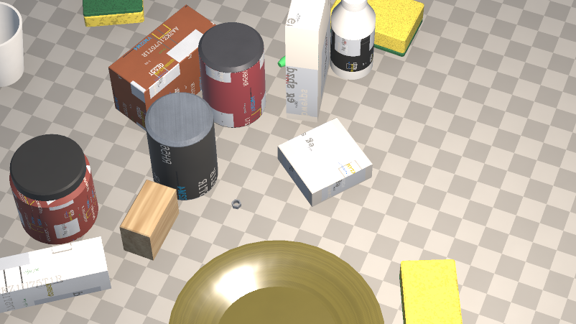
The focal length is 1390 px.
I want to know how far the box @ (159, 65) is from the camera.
1.58 m
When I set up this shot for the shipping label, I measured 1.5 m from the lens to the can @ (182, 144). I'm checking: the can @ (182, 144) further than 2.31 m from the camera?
No
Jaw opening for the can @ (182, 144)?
0.07 m
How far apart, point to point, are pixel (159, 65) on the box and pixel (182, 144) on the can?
0.14 m
